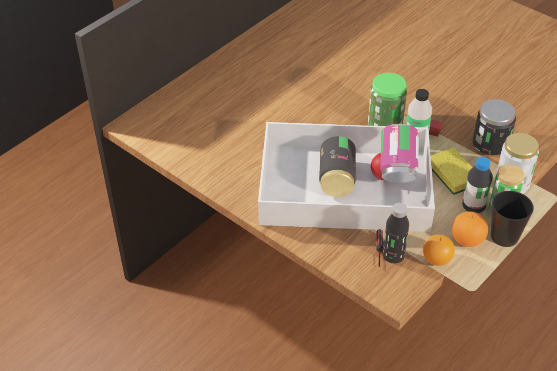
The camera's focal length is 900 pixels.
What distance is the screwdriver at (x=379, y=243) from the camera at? approx. 1.95 m
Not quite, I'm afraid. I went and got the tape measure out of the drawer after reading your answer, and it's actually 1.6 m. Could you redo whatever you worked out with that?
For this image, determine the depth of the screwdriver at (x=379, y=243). 1.6 m
